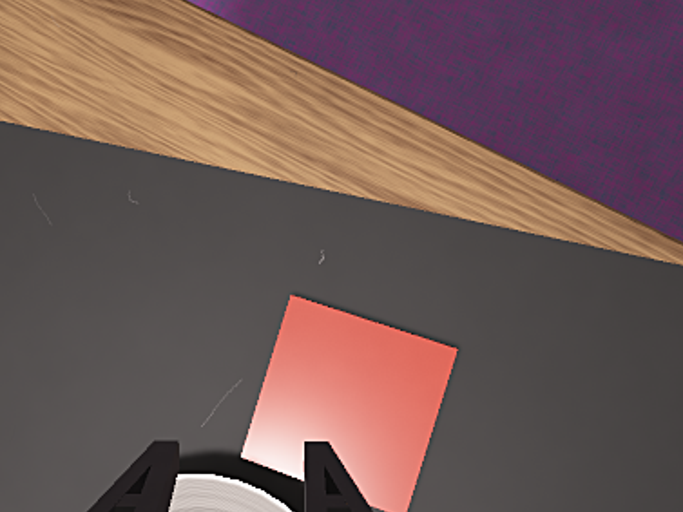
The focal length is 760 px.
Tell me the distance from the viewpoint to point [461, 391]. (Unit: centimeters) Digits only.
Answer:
39.5
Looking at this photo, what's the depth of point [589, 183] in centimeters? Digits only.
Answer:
104.5
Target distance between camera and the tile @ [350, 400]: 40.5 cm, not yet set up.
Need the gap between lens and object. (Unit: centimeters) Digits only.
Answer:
40
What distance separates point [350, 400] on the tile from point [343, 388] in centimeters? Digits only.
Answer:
0.8
